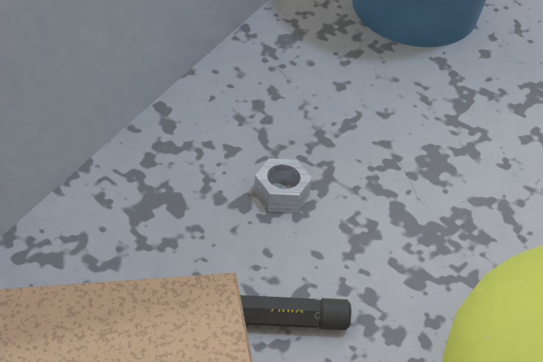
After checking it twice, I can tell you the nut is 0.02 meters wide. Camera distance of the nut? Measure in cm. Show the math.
Real size = 2.0 cm (as stated)
Edges: (254, 184), (310, 187)
Size in the image = √((310 − 254)² + (187 − 184)²) = 56 px
Focal length ≈ 1320 px
Distance from the camera = focal length × real size ÷ size in the image = 1320 × 2.0 ÷ 56 = 47.1 cm
